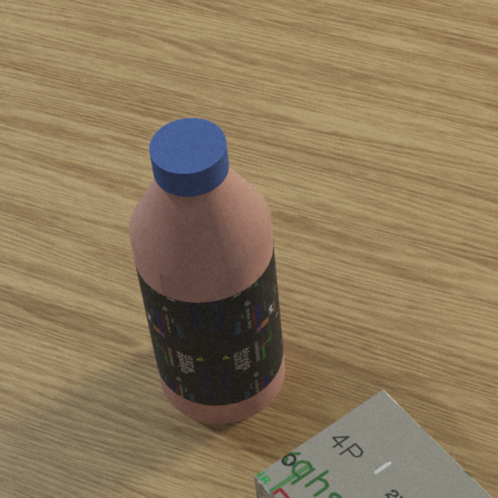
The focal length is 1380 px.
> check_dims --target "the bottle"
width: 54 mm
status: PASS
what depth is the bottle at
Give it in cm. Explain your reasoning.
True size ≈ 5.4 cm (from the question)
Edge pixels: (140, 284), (274, 256)
Size in pixels = sqrt((274 - 140)^2 + (284 - 256)^2) = 137 px
Distance from the camera = focal length * true size / size in pixels = 1380 * 5.4 / 137 = 54.4 cm
